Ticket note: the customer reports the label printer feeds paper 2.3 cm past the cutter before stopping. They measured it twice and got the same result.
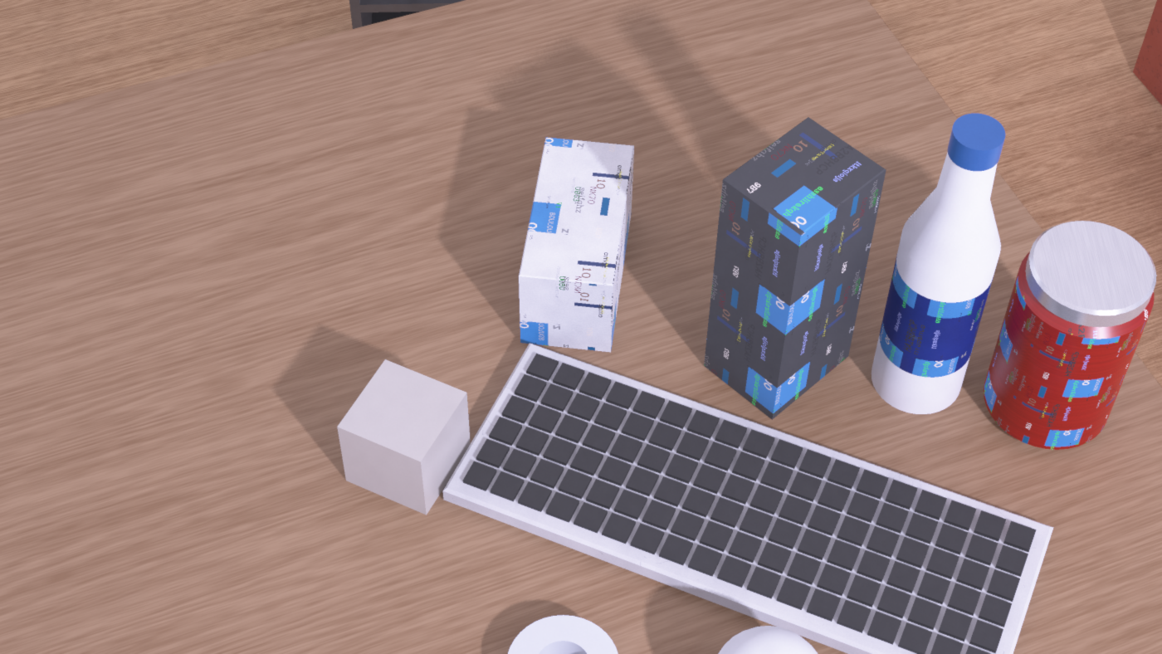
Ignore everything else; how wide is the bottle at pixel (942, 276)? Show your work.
Distance from the camera ≈ 108.4 cm
Opposite edges: (898, 250), (993, 276)
Apparent span = √((993 - 898)² + (276 - 250)²) = 98 px
Focal length ≈ 1790 px
Actual span = distance from the camera × apparent span / focal length = 108.4 × 98 / 1790 = 5.9 cm
